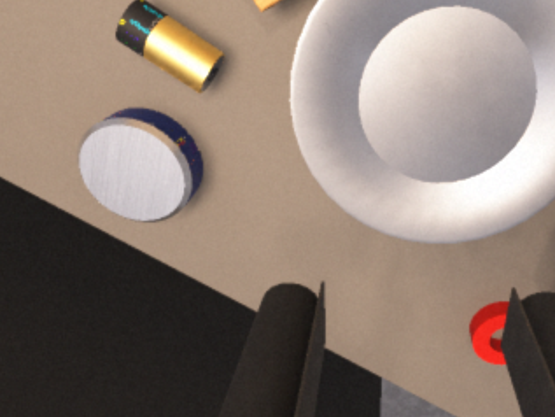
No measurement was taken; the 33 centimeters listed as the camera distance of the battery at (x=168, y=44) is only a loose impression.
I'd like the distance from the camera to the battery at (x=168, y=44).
32.9 centimeters

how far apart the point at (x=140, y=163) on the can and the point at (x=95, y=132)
3.6 centimeters

